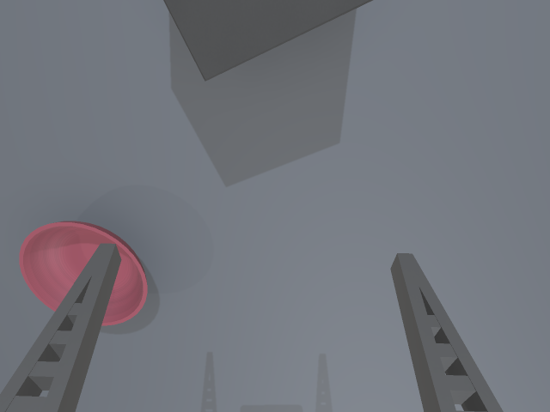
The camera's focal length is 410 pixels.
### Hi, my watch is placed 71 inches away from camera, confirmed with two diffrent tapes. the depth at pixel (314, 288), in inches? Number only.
12.2

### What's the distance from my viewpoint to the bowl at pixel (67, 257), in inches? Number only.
12.1

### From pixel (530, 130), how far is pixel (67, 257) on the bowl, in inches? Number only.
12.8

